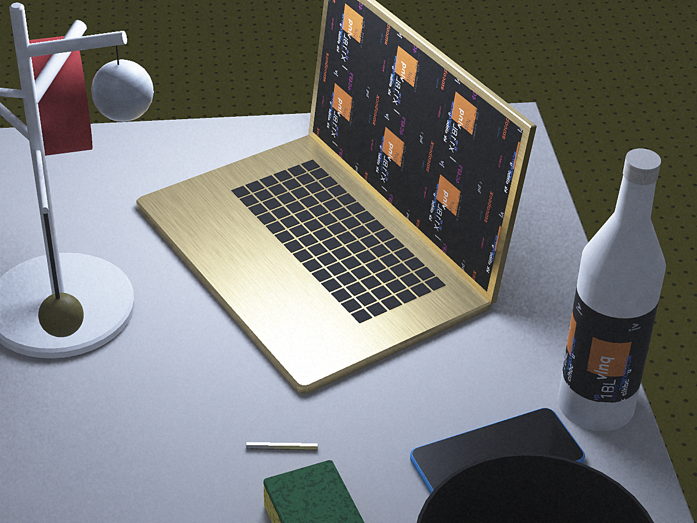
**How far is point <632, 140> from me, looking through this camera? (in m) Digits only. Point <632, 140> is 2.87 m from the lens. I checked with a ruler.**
2.87

